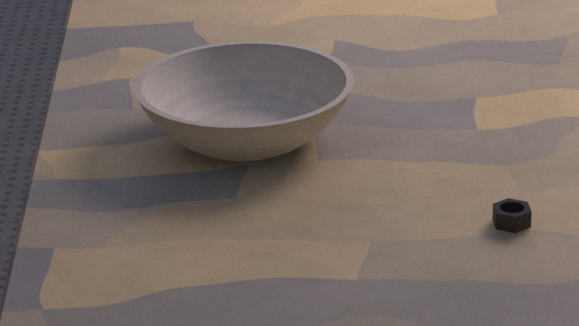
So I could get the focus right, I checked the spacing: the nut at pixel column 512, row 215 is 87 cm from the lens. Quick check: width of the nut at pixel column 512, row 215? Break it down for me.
Distance = 87.0 cm (given)
Opposite edges: (492, 215), (531, 215)
Size in pixels = 531 - 492 = 39 px
Focal length ≈ 1760 px
Physical size = distance · size in pixels / focal length = 87.0 · 39 / 1760 = 1.9 cm
